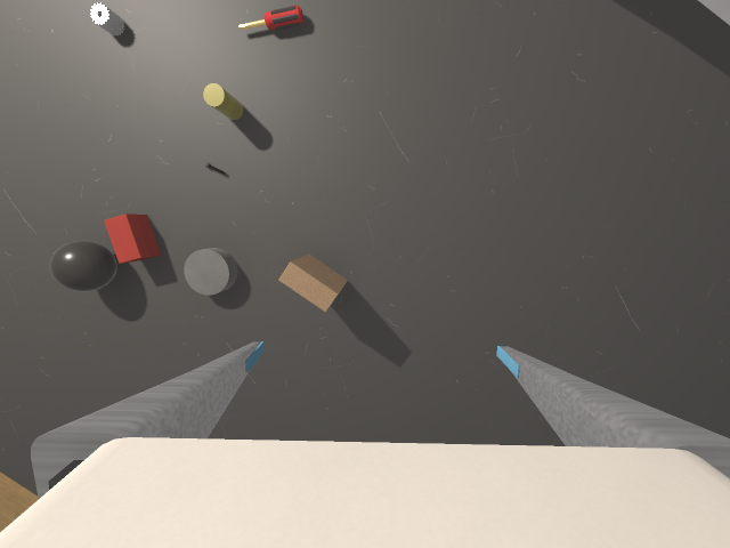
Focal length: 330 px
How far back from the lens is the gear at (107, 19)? 390 mm
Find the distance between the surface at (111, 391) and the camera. 492 mm
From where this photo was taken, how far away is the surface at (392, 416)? 469 mm
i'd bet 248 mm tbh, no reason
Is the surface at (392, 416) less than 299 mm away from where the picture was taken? no
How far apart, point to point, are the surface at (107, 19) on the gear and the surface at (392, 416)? 618 mm
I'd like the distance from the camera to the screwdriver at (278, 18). 382 mm
